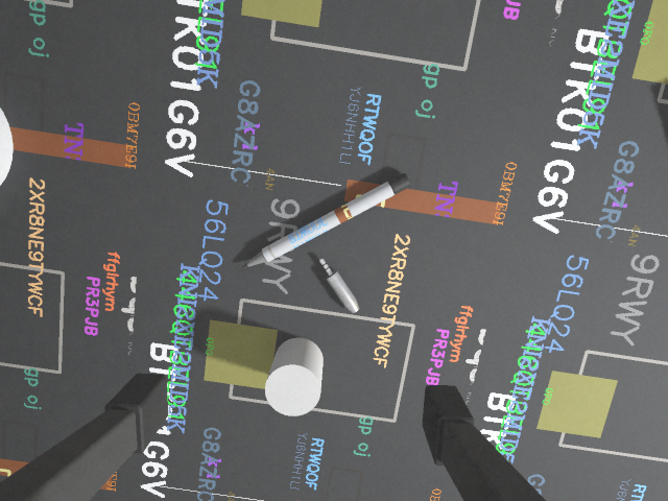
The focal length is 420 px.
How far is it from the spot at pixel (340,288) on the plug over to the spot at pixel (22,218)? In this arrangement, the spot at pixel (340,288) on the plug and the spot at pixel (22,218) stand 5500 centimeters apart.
About 23.5 centimeters, going by the photo. Is 5500 centimeters a typo?
